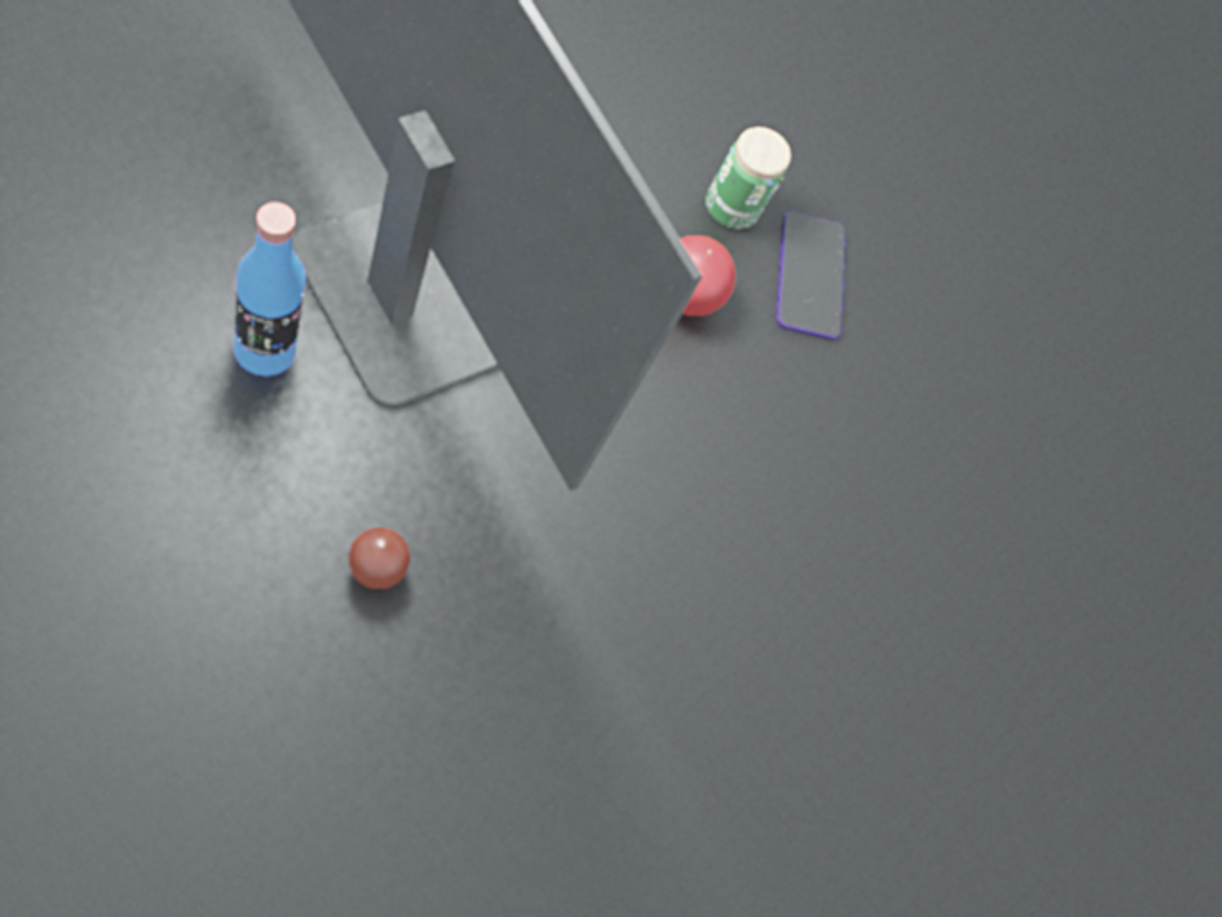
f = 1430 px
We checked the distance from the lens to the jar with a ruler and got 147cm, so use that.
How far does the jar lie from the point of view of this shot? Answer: 147cm
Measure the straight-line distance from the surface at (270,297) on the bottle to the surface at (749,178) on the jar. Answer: 52cm
